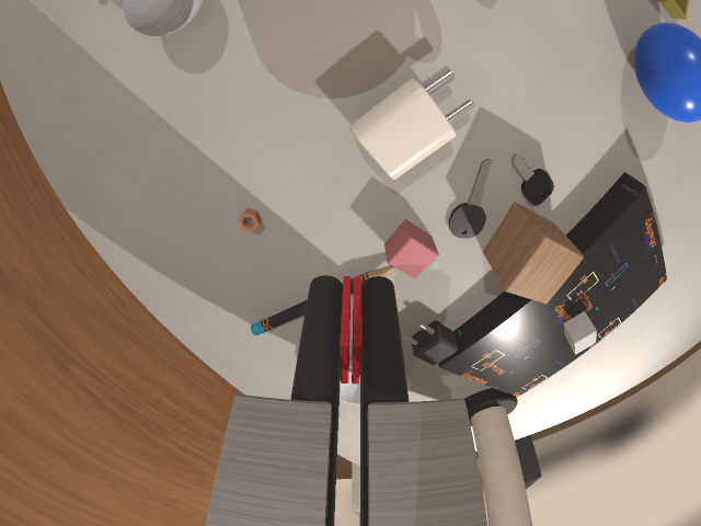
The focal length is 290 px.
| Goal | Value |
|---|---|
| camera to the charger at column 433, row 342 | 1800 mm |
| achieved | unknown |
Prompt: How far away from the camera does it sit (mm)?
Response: About 228 mm.

